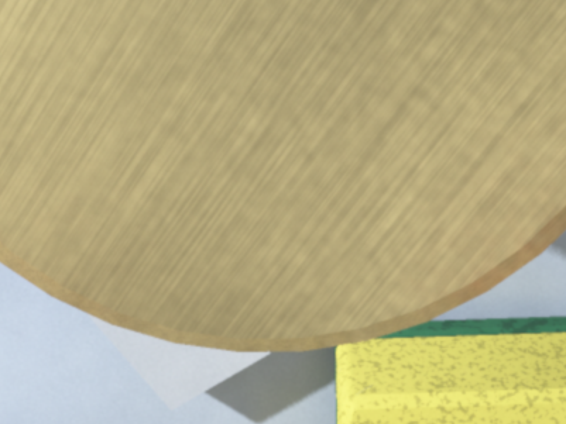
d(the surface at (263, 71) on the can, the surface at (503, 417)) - 5.2 inches.
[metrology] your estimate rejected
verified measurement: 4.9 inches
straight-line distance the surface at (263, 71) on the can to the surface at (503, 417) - 4.9 inches.
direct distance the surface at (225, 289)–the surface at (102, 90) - 0.8 inches.
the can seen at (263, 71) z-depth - 3 inches.
